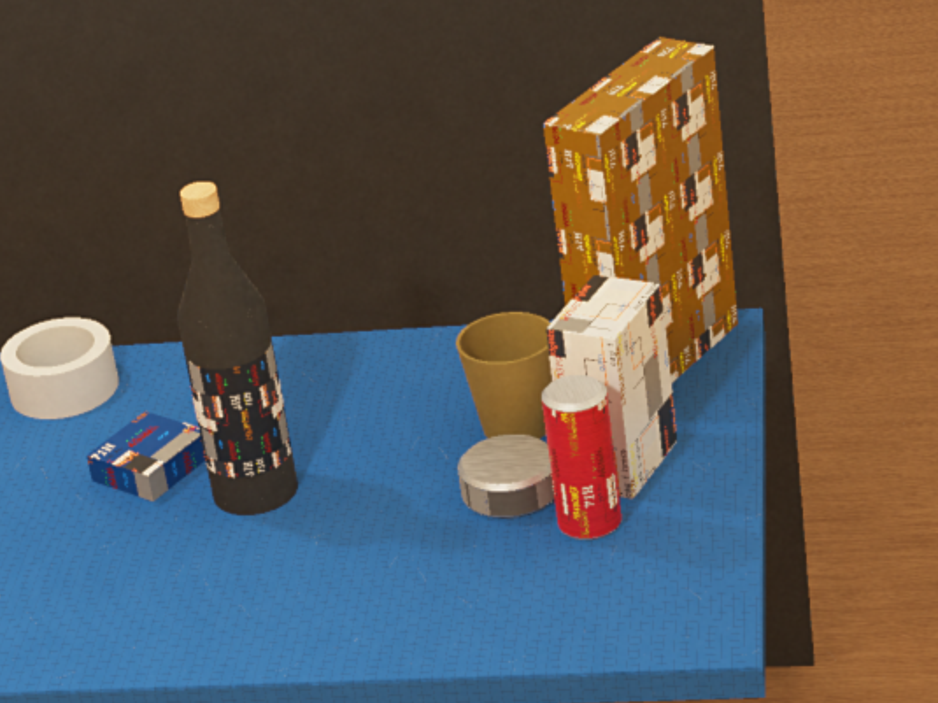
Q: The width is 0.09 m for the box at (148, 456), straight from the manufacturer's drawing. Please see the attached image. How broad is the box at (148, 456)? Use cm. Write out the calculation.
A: Physical span ~ 9.0 cm (from the question)
So the width is 9.0 cm.
